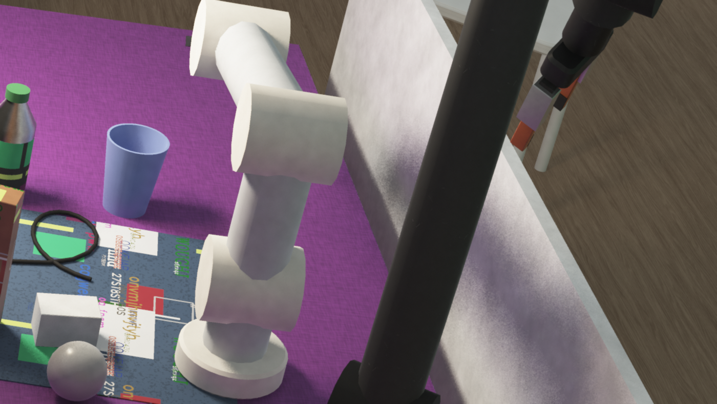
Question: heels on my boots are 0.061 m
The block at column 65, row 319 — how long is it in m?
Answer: 0.08 m

